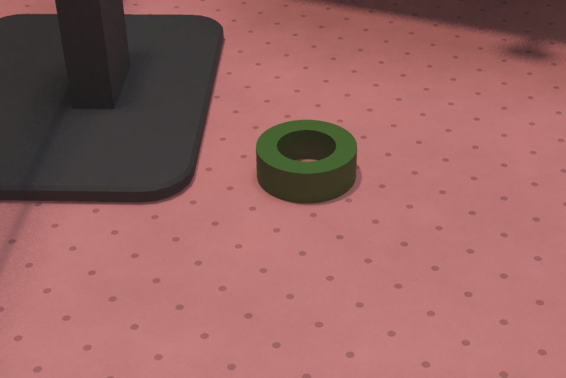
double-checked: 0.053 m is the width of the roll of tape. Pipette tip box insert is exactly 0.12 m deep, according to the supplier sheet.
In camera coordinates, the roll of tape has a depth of 0.482 m.
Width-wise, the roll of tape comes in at 0.053 m.
